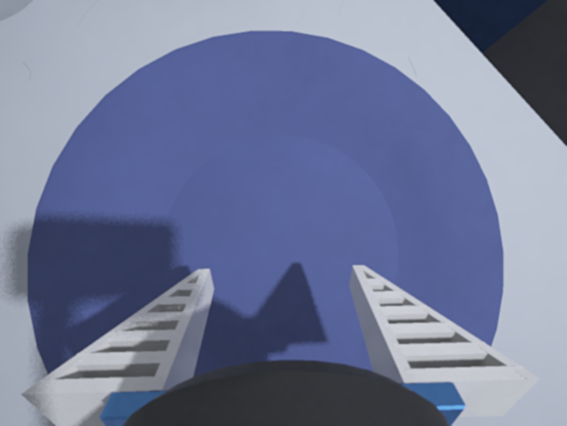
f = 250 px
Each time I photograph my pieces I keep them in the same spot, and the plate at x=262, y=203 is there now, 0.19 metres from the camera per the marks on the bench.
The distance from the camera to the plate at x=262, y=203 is 0.19 metres.
